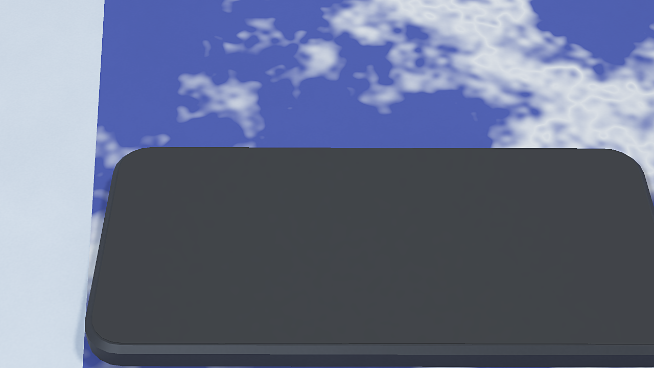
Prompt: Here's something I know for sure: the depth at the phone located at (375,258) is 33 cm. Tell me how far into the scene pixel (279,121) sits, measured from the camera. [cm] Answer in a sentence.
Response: Along the camera's viewing axis, pixel (279,121) is 38.7 centimeters out.

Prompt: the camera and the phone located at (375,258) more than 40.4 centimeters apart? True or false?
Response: False

